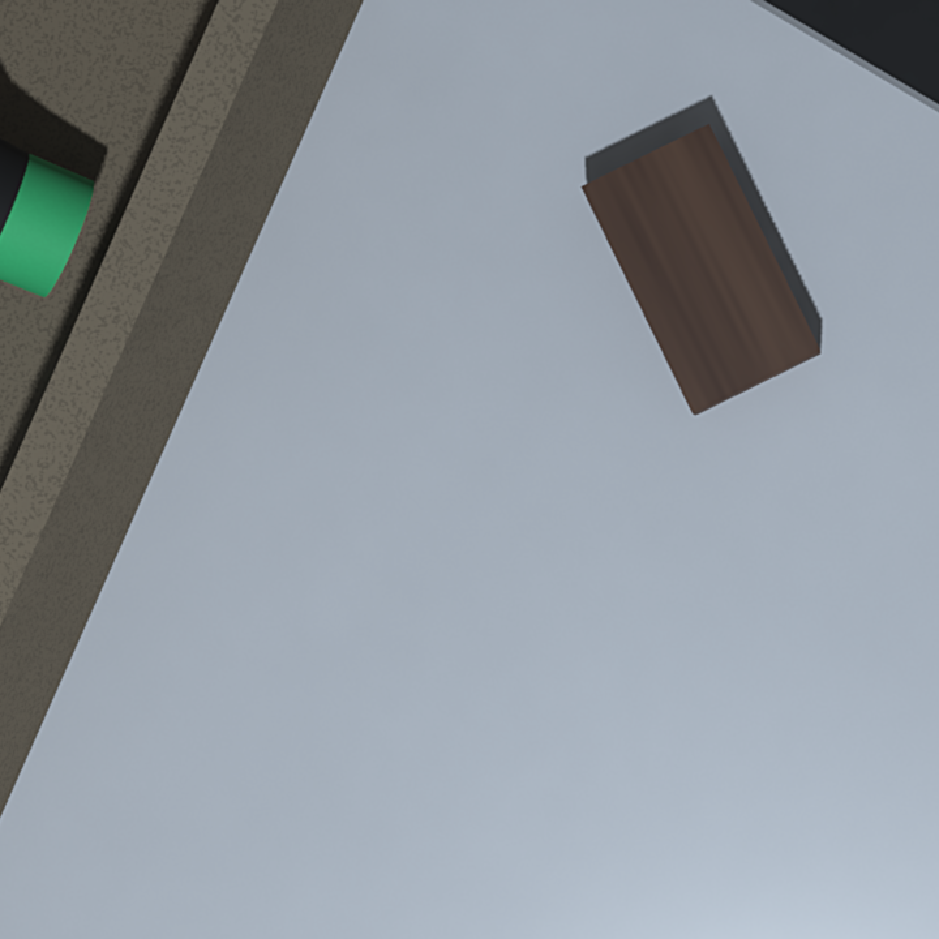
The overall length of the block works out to 2.4 inches.
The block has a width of 1.3 inches.
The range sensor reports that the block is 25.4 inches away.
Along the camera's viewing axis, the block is 25.4 inches out.
